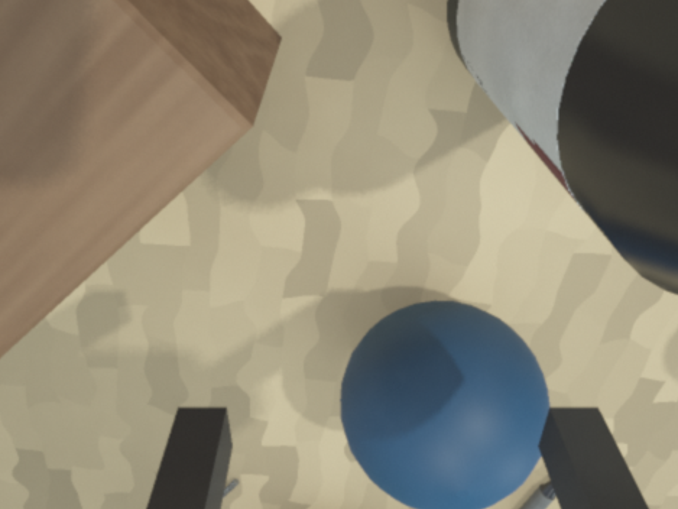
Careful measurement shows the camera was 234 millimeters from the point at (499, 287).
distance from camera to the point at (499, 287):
234 millimeters
